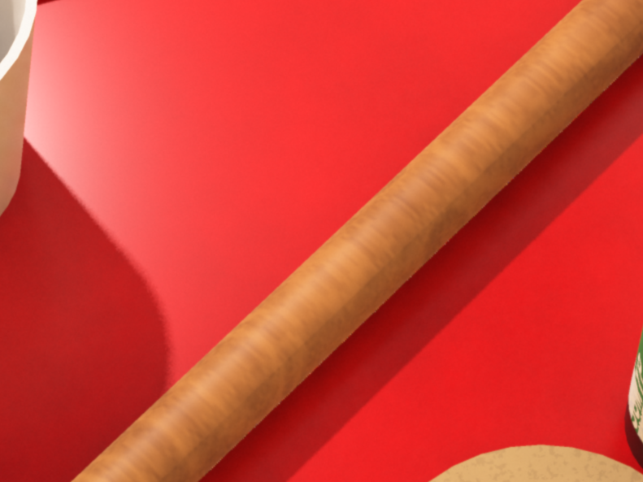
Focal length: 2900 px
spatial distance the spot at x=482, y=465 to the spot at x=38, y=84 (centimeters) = 18.8
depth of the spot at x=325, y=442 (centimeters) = 84.2
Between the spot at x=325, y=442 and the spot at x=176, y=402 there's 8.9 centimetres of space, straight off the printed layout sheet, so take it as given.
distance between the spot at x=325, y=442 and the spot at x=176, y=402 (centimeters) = 8.9
